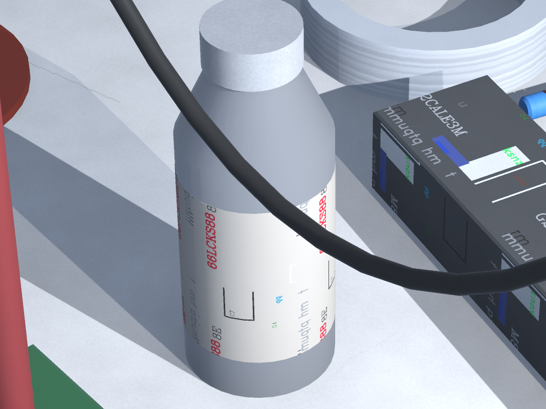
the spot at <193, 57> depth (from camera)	87.1 cm
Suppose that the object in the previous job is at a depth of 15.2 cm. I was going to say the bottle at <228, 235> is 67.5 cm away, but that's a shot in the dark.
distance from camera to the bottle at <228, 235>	68.7 cm
